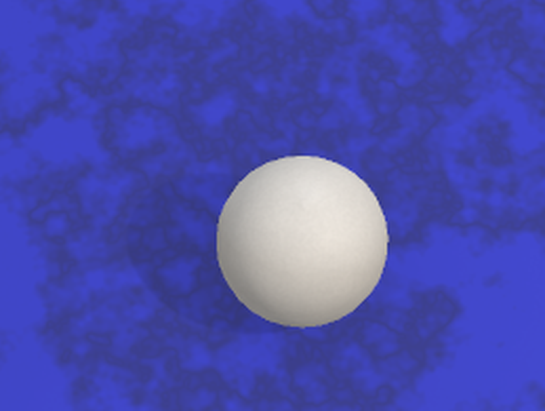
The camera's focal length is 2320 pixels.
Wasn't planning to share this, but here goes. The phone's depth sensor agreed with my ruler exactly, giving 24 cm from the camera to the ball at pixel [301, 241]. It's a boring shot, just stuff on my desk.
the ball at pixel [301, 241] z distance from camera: 24 cm
